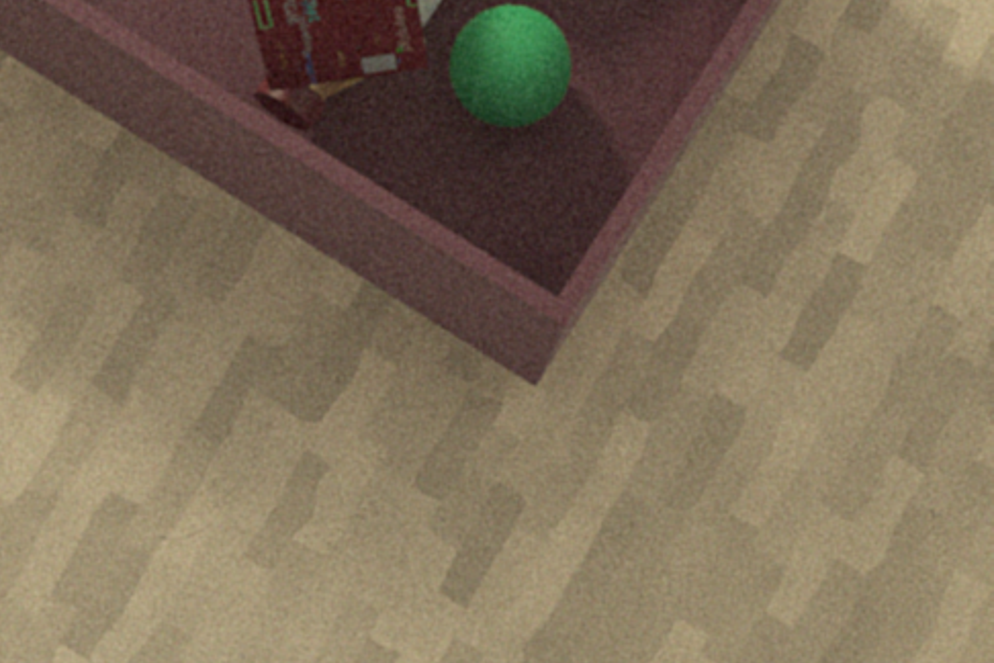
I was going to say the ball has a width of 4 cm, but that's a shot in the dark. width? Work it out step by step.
Distance ~ 126.4 cm
Edge pixels: (450, 66), (569, 66)
Size in pixels = 569 - 450 = 119 px
Focal length ~ 2810 px
Actual size = distance * size in pixels / focal length = 126.4 * 119 / 2810 = 5.4 cm
